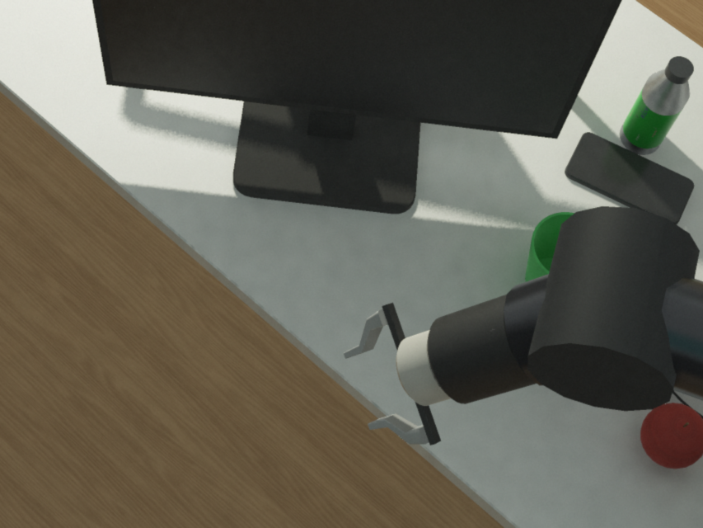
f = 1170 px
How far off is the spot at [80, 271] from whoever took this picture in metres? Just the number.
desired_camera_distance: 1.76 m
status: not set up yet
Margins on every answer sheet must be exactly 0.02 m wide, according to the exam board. 2.14
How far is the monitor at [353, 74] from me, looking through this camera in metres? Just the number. 1.29
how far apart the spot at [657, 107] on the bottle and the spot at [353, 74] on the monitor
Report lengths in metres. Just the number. 0.37
